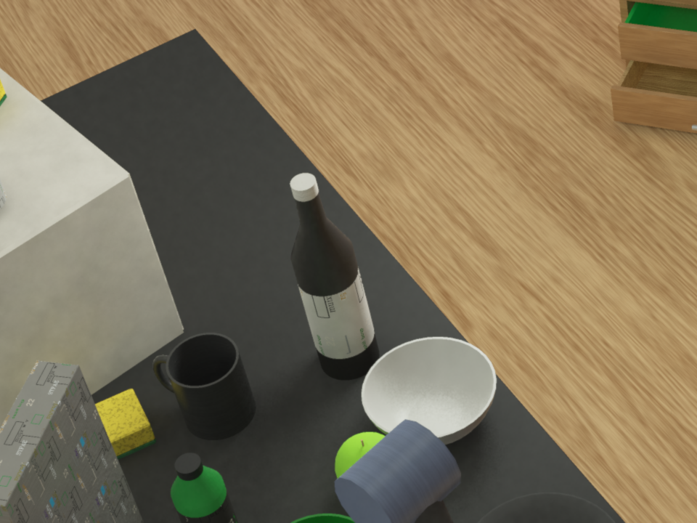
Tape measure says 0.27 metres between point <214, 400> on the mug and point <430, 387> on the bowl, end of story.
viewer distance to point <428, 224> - 3.86 metres
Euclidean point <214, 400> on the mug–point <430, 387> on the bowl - 0.27 metres
